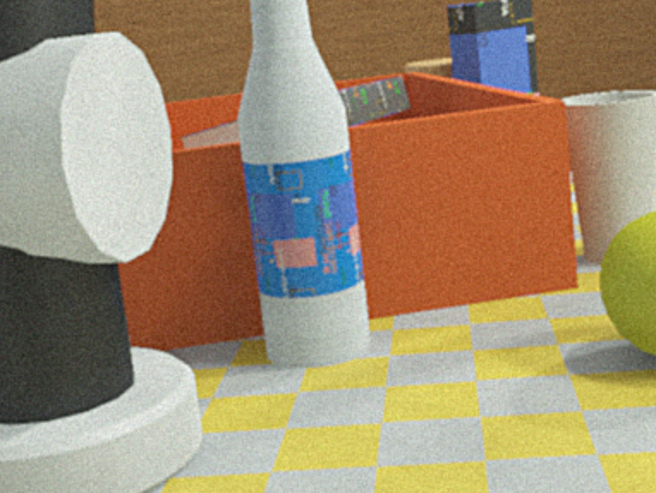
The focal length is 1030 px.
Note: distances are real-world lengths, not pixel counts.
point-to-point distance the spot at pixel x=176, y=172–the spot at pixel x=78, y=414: 202mm
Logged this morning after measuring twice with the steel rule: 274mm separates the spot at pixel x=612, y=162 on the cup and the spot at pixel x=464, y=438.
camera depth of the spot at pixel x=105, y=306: 423mm
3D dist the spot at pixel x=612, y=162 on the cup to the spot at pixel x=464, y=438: 274mm
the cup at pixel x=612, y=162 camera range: 643mm
